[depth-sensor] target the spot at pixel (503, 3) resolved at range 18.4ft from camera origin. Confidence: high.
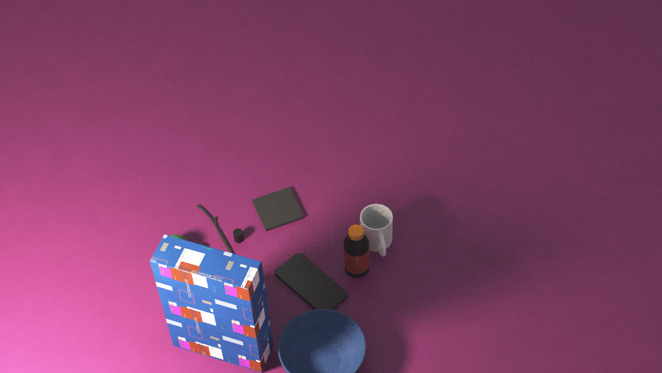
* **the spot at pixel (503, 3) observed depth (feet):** 18.4
